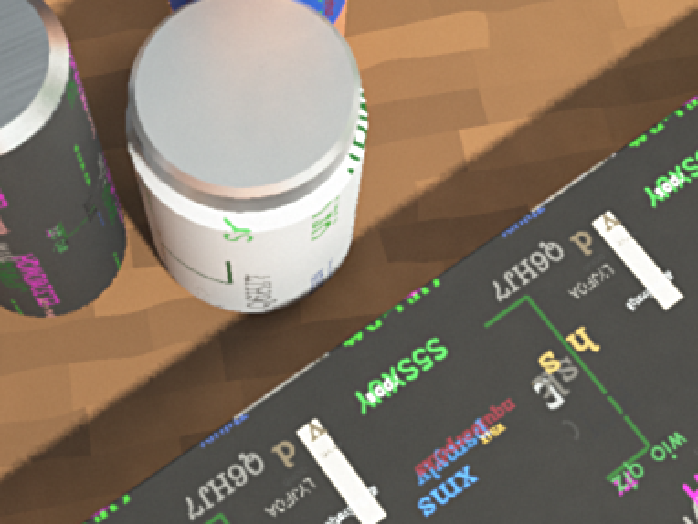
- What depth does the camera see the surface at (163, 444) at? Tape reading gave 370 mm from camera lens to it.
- 370 mm
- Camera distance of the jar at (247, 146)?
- 304 mm
